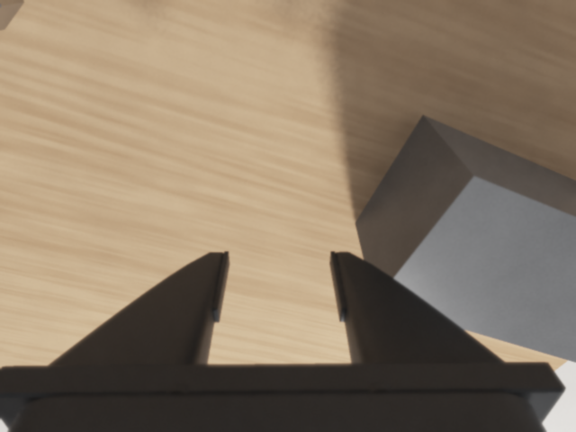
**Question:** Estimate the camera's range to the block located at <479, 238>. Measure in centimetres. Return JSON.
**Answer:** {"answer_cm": 9.7}

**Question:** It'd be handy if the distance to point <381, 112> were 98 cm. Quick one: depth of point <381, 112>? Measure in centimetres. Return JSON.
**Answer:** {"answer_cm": 12}

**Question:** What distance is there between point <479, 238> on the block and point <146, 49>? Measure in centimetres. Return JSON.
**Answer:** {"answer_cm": 11}

